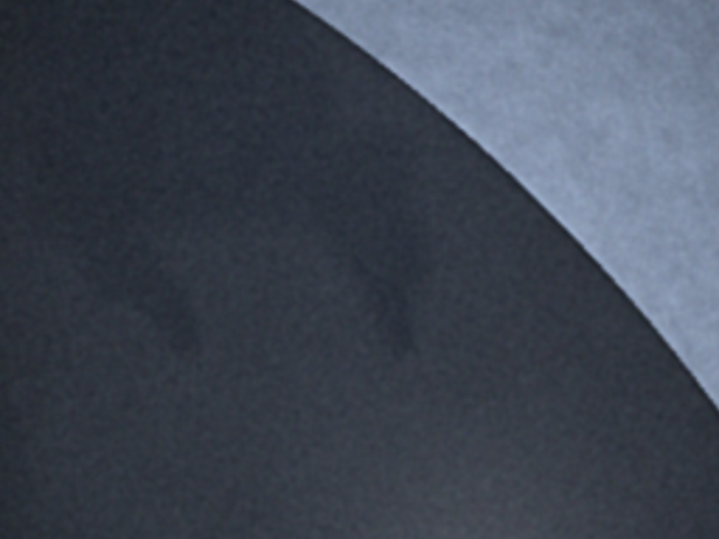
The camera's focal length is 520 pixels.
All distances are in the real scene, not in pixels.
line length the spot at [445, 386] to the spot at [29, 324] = 17.4 centimetres.
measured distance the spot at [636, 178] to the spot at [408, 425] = 85.7 centimetres.
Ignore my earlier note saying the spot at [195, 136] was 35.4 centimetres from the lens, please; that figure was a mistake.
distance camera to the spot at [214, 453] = 18.2 centimetres.
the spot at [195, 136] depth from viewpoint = 20 centimetres.
